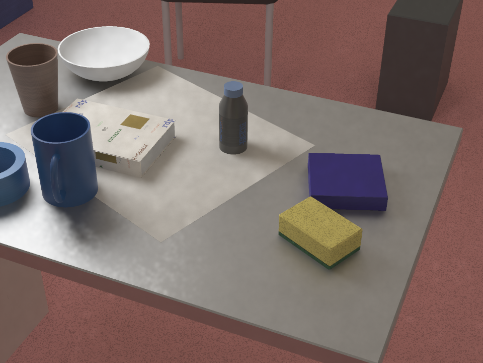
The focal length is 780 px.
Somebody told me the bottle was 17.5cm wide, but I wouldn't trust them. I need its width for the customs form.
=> about 4.5cm
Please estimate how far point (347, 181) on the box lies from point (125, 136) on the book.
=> about 36.2cm
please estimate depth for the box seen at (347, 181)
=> about 115.9cm
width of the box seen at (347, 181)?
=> about 11.4cm
